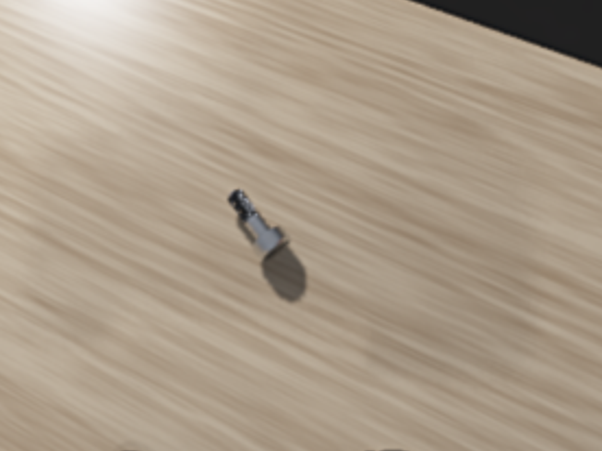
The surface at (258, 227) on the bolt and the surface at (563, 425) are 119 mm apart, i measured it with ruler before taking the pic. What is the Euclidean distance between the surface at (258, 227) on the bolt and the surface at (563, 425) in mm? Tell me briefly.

119 mm

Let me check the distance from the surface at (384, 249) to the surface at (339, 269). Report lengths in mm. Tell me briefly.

It comes to 18 mm.

